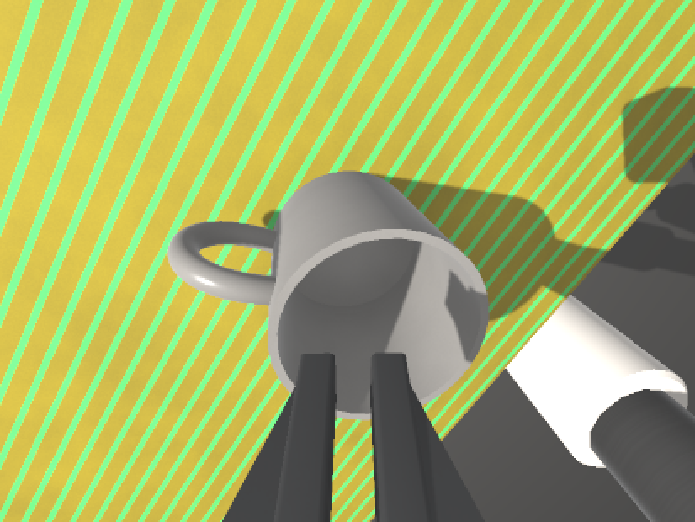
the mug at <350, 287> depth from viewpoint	21 centimeters
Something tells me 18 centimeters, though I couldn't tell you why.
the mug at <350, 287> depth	21 centimeters
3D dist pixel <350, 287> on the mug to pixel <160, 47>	13 centimeters
